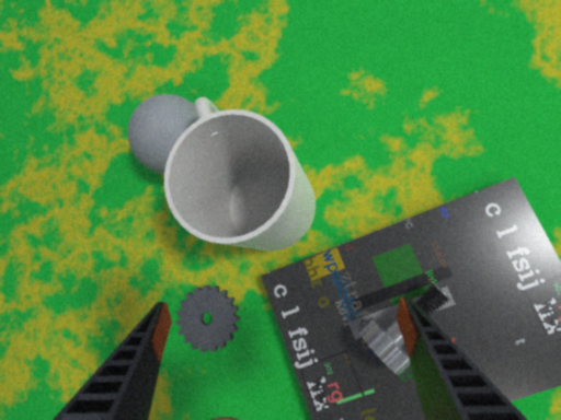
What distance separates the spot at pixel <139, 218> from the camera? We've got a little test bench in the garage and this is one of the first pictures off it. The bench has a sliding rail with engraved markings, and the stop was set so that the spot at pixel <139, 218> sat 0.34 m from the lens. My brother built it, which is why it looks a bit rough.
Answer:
0.34 m
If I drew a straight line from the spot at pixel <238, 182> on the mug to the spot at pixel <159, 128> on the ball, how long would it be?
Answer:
0.081 m
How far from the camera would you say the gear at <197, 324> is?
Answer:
0.307 m
